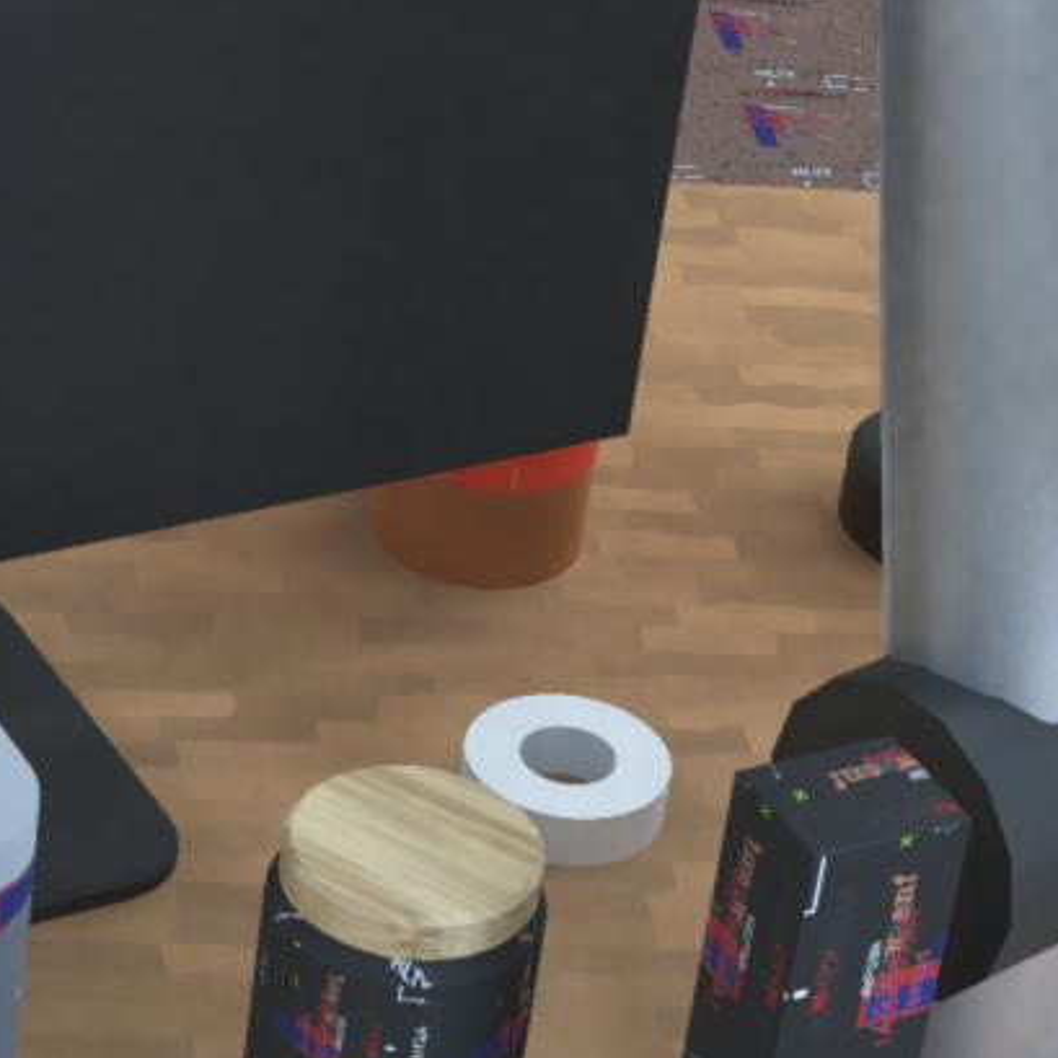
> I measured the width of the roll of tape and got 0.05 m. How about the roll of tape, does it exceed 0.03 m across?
Yes.
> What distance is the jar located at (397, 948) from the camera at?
0.95 m.
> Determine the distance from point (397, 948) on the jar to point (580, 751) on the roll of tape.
0.2 m.
